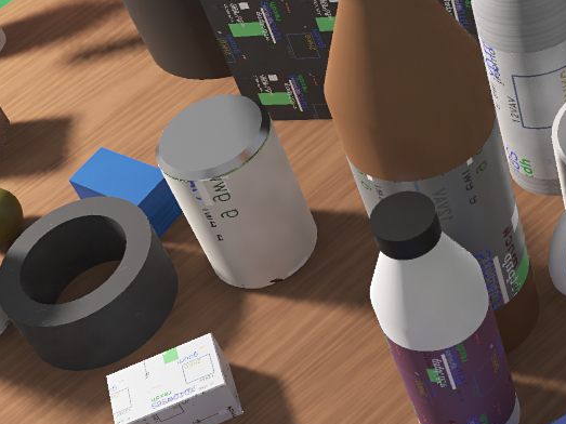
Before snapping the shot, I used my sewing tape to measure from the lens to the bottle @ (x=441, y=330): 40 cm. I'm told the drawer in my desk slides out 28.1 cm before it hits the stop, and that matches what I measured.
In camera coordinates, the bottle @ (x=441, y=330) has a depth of 40 cm.
